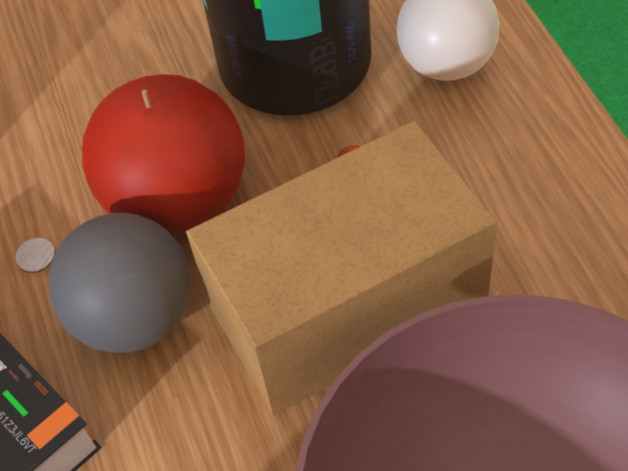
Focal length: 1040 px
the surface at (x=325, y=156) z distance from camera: 573 mm
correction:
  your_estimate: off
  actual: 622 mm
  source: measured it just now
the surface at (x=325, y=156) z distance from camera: 622 mm
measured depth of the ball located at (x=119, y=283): 504 mm
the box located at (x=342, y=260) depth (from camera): 489 mm
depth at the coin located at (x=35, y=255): 595 mm
